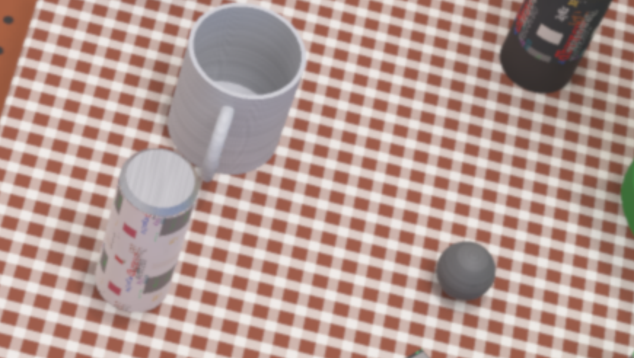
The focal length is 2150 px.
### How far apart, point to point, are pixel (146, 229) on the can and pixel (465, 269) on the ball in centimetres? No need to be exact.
25 cm

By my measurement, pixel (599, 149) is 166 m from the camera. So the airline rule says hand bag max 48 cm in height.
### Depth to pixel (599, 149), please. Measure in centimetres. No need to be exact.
I think there's been a mix-up: it looks like 166 cm, not 166 m.

